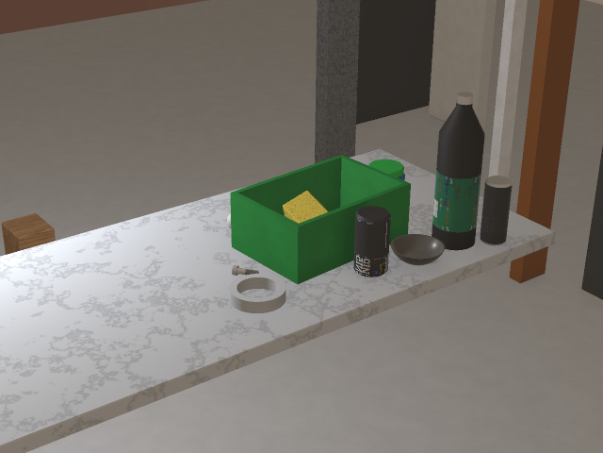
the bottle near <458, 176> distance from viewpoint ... 1.98 m
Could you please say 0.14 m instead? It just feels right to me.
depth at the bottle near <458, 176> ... 1.98 m
